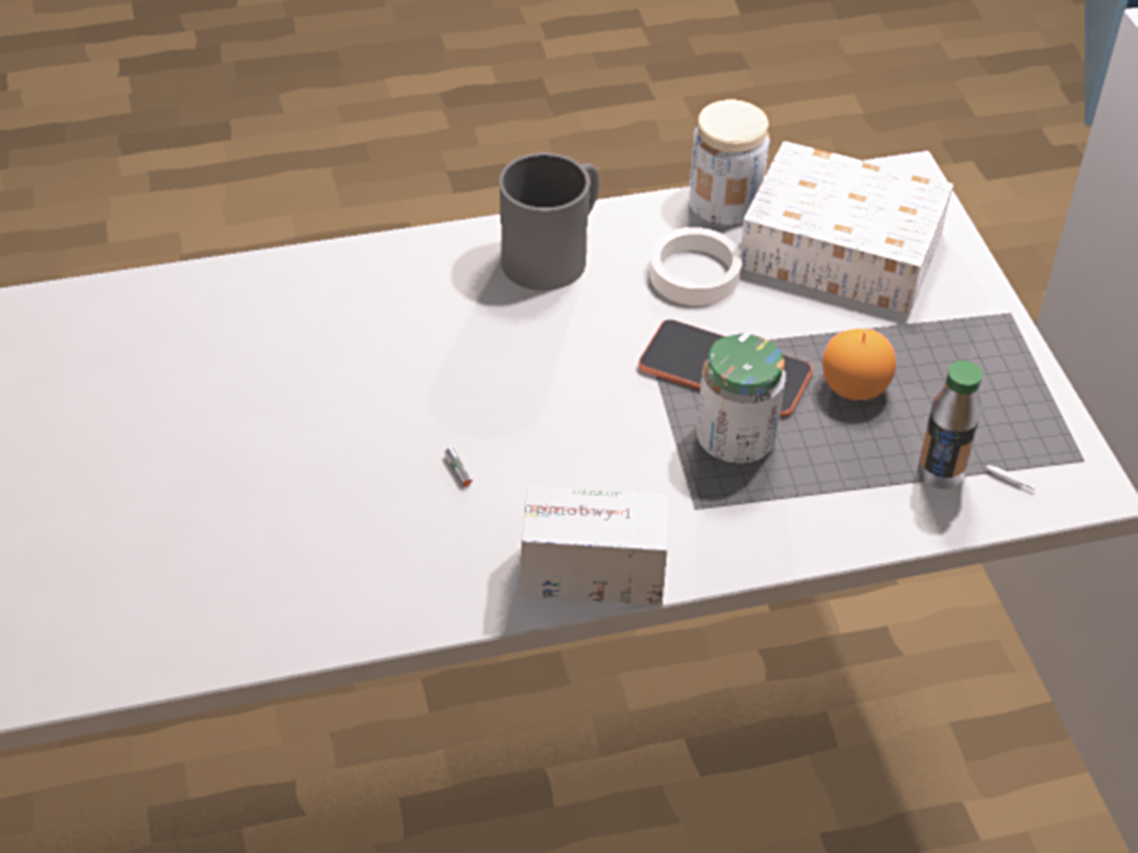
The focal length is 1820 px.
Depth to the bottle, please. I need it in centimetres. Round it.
163 cm
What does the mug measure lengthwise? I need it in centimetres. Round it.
14 cm
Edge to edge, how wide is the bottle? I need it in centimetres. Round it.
4 cm
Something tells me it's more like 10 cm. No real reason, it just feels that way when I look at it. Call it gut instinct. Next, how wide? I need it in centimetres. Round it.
4 cm
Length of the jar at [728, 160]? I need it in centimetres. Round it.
13 cm
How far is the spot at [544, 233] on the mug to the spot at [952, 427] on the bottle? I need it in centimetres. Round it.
45 cm
